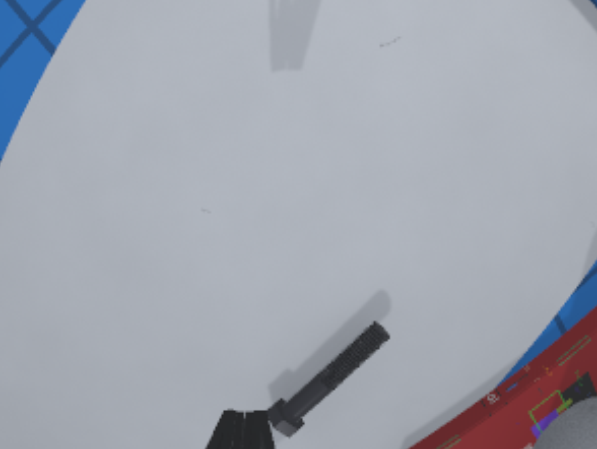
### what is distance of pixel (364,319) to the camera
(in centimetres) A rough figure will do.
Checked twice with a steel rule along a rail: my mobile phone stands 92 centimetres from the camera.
Approximately 19 centimetres.

